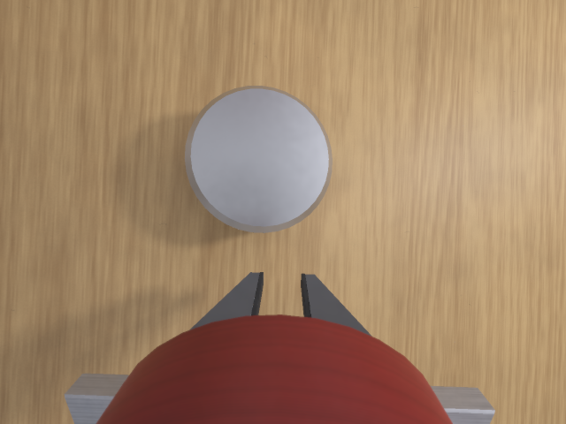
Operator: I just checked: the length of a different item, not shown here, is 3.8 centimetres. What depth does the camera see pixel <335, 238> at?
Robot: 16.9 centimetres.
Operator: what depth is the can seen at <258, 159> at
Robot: 12.4 centimetres.
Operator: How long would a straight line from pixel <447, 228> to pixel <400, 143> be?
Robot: 8.2 centimetres.
